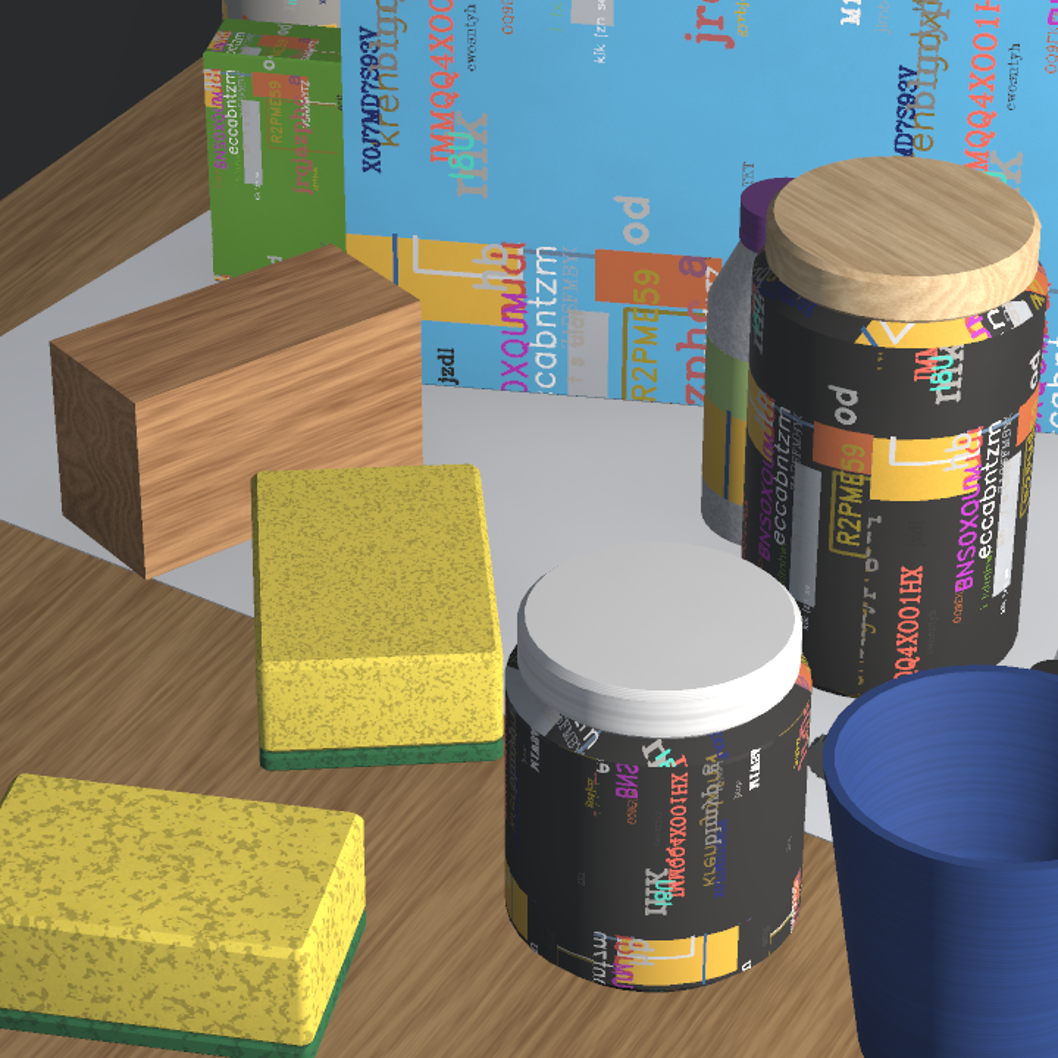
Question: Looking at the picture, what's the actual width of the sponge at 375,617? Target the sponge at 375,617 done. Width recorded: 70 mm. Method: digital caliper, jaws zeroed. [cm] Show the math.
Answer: True size ≈ 7.0 cm (your figure)
There's nothing to calculate: the width is 7.0 cm.
